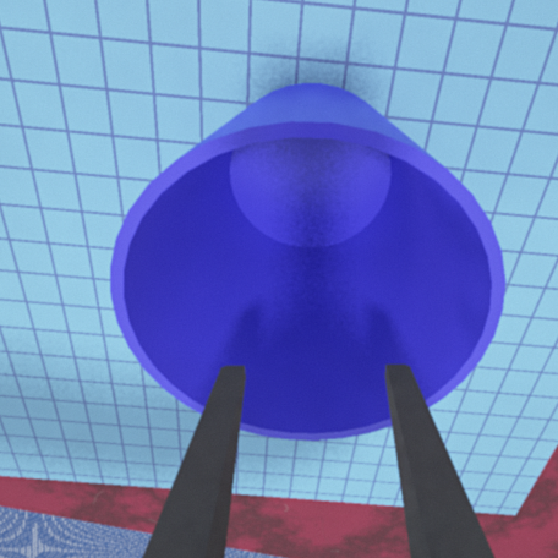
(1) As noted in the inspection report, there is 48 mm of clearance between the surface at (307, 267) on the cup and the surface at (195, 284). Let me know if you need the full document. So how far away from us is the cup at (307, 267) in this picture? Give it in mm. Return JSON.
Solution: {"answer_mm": 180}
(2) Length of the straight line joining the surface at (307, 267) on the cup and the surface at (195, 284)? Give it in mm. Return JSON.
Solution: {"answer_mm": 48}
